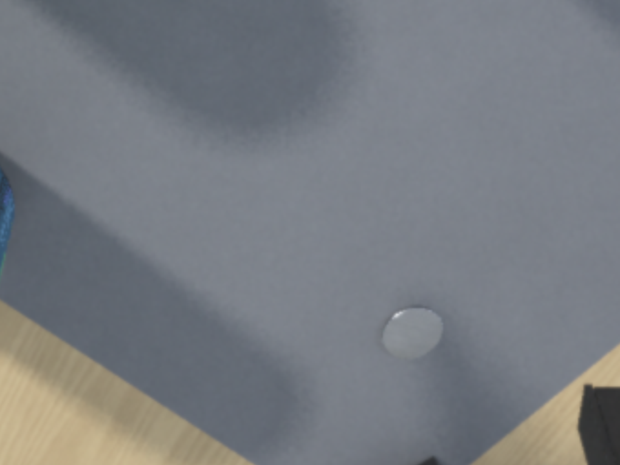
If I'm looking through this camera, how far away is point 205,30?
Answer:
about 255 millimeters
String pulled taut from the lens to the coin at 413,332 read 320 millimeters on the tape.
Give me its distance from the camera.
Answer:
320 millimeters
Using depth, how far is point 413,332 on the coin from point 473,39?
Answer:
about 107 millimeters
